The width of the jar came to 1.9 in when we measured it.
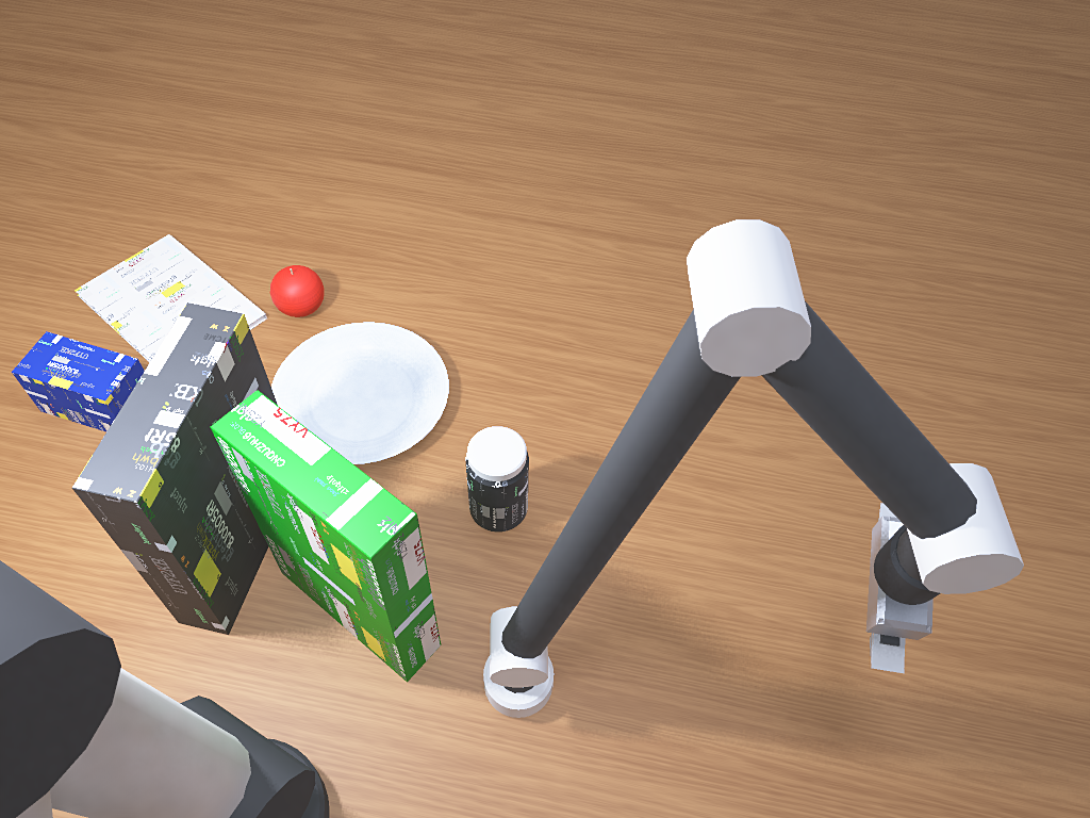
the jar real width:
1.9 in
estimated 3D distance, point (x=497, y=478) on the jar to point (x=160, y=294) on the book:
17.5 in
